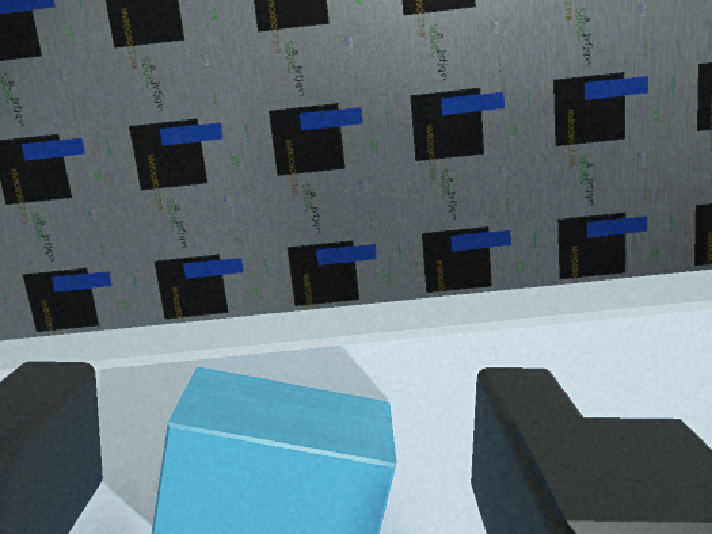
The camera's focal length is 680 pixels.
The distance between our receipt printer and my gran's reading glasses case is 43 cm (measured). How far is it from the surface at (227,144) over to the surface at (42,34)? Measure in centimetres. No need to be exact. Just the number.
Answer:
27
